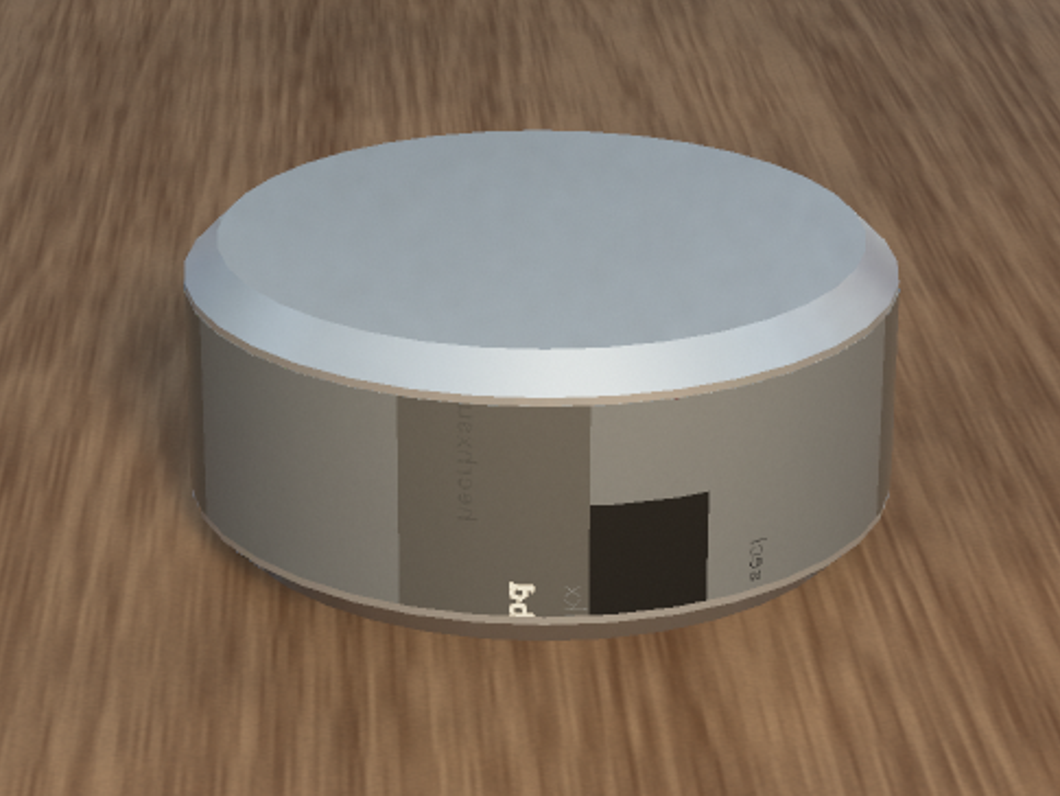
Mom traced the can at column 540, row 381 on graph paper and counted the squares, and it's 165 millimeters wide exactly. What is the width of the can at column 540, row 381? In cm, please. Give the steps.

True span ≈ 16.5 cm (from the question)
Answer: 16.5 cm
